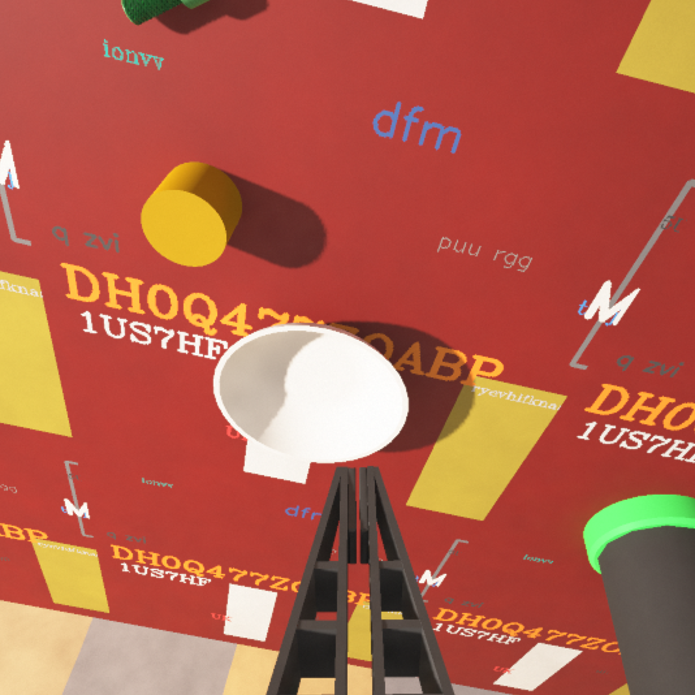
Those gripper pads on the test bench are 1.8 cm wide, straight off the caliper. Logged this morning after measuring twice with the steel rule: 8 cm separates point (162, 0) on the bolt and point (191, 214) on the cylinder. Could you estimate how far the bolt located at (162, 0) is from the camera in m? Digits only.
0.21

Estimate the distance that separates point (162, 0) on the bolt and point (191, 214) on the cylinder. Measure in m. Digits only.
0.08

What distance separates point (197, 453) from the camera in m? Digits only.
0.414

